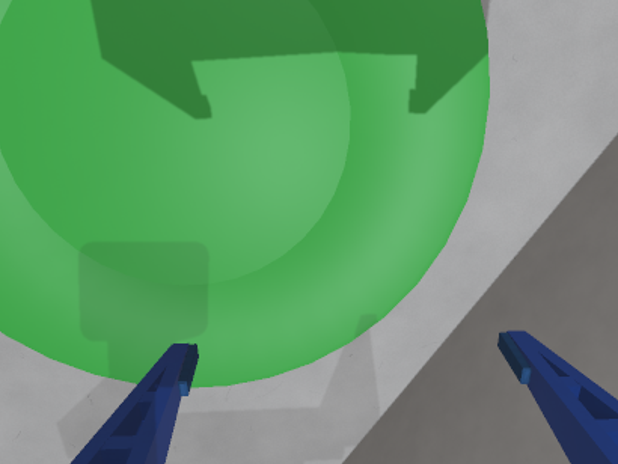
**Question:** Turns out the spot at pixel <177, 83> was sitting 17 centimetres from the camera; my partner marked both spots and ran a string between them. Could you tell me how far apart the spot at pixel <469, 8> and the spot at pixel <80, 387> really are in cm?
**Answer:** about 20.1 centimetres

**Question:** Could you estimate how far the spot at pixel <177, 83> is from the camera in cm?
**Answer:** 17 centimetres

